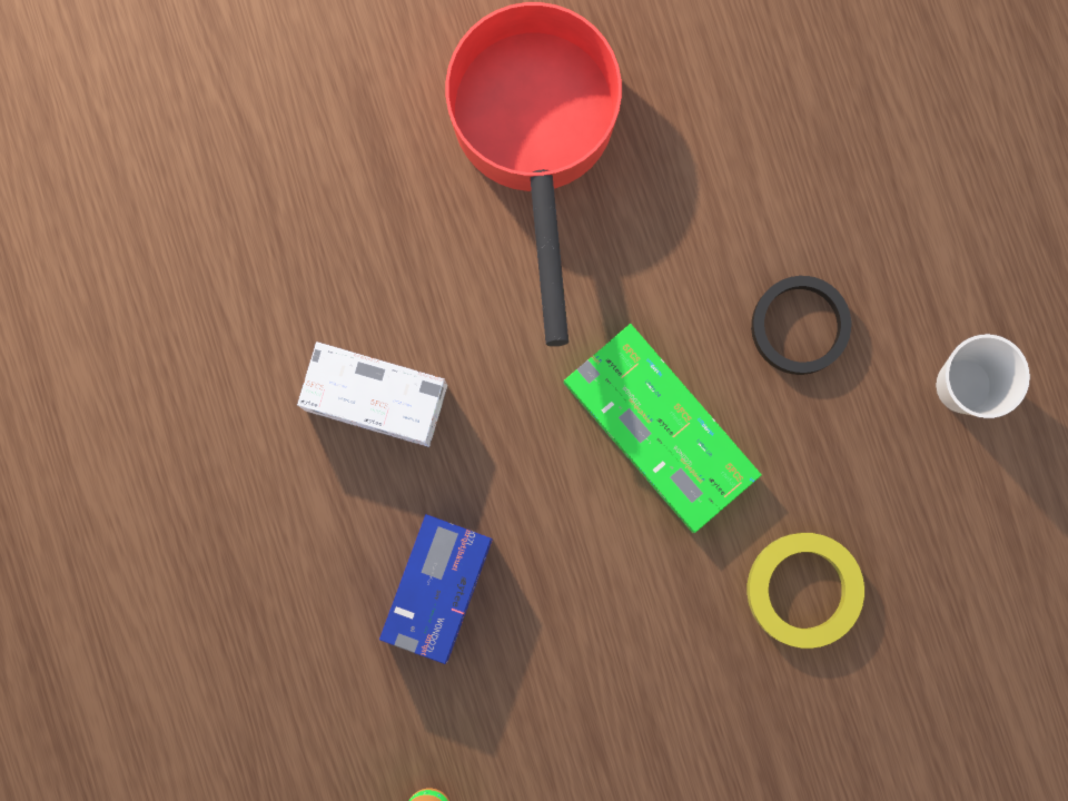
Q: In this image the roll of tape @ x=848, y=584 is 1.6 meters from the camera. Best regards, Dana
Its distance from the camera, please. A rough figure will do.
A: 1.6 meters
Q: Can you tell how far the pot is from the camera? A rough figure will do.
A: about 1.6 meters
